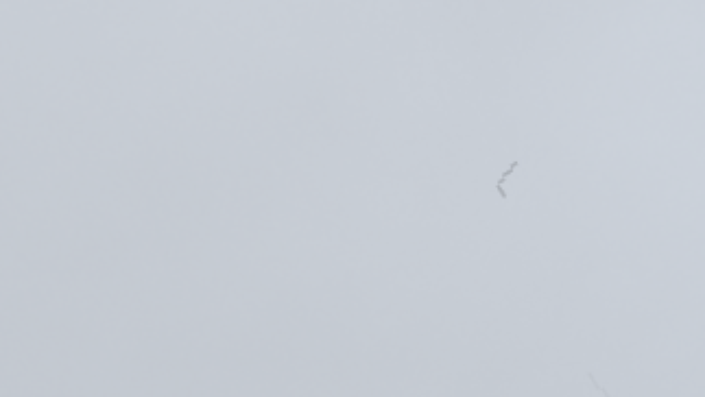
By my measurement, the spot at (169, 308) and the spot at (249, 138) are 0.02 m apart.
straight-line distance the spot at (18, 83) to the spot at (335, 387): 0.04 m
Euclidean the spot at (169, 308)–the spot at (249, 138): 0.02 m
